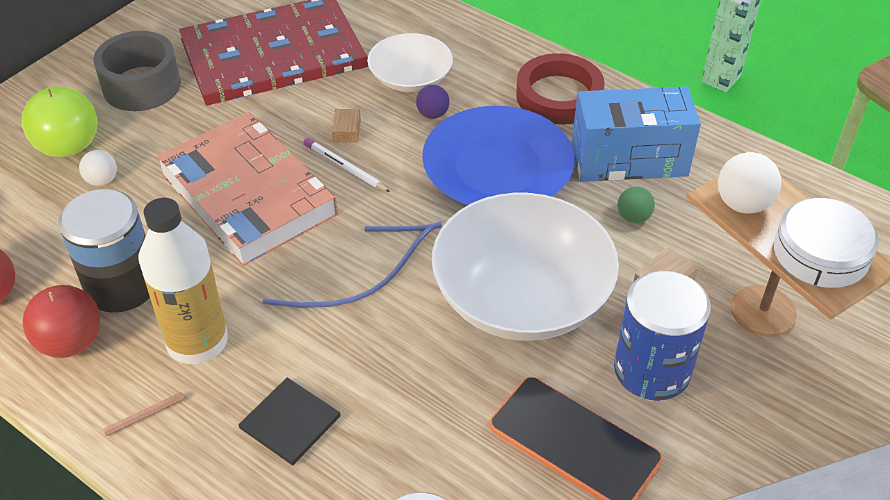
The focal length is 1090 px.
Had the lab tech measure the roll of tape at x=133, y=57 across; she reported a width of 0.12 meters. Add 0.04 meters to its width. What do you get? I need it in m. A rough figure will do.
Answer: 0.16 meters
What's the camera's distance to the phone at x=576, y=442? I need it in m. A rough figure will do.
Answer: 1.28 meters
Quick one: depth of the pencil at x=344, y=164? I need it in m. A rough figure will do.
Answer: 1.6 meters
